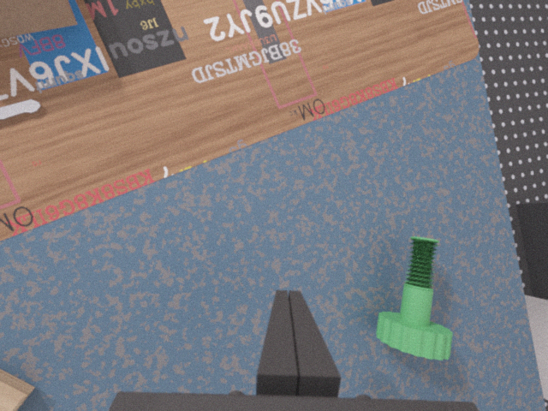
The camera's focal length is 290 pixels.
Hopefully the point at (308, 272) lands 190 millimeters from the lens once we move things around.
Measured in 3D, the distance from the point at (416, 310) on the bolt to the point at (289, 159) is 139 millimeters.
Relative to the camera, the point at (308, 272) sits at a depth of 218 millimeters.
